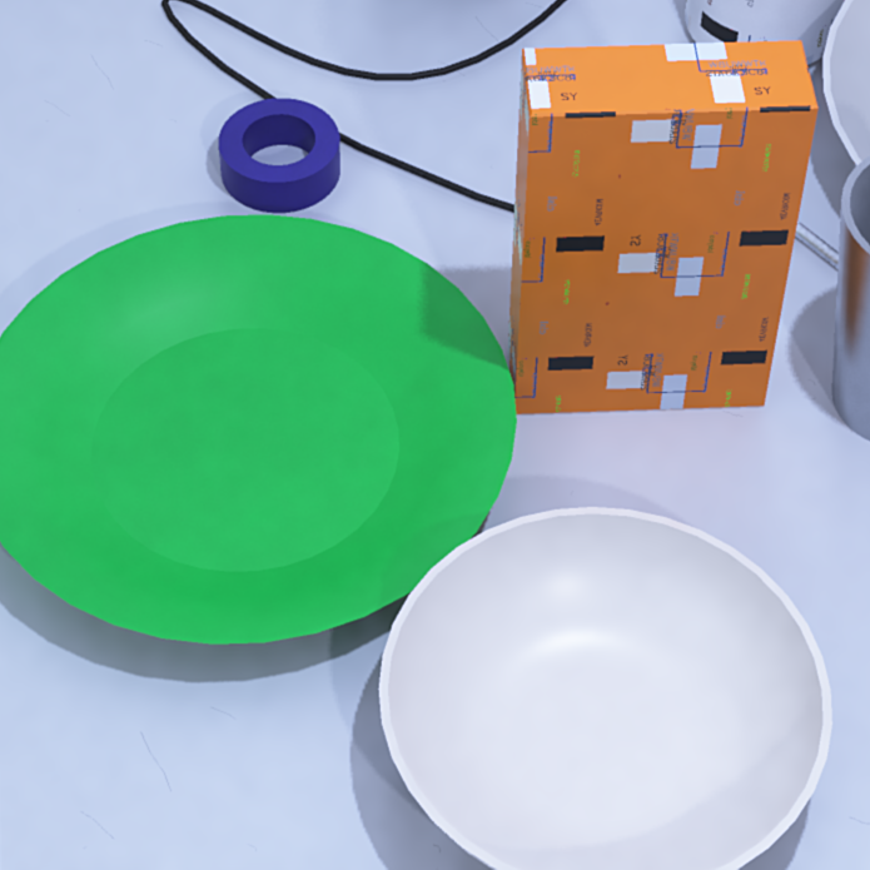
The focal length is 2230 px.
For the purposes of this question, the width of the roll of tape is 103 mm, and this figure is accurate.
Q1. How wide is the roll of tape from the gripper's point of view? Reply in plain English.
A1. The answer is 103 mm.

